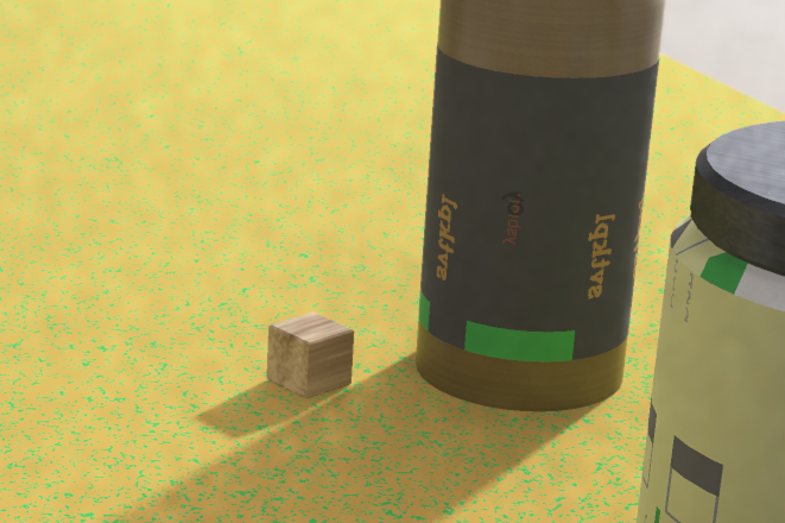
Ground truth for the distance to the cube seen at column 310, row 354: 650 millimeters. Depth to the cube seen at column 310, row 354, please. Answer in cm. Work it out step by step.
Distance from the camera = 65.0 cm (as stated)
So the depth is 65.0 cm.
